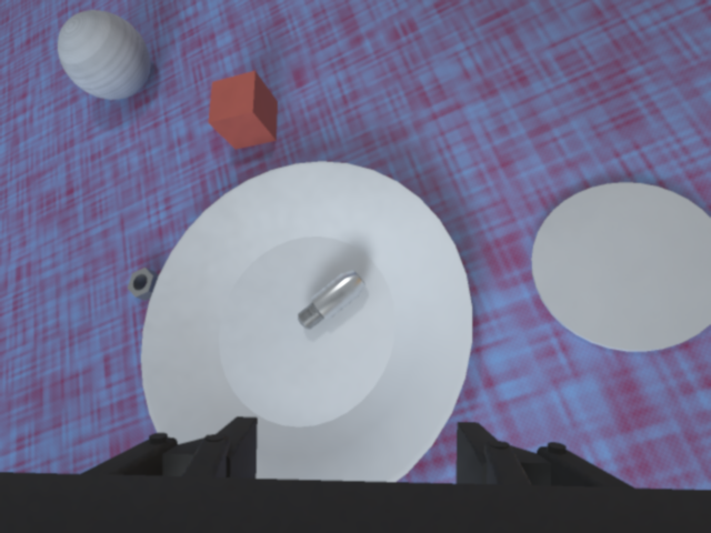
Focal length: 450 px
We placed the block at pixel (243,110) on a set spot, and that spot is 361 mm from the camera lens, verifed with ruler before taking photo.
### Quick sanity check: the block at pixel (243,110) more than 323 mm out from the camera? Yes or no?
Yes

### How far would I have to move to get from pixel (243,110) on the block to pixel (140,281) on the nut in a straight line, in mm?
169

